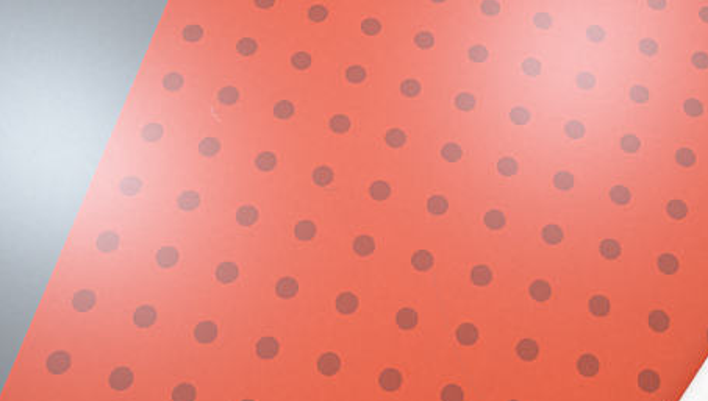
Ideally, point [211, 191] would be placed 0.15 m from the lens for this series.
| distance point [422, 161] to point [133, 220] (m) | 0.077 |
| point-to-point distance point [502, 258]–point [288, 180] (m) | 0.061 |
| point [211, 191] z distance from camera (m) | 0.204 |
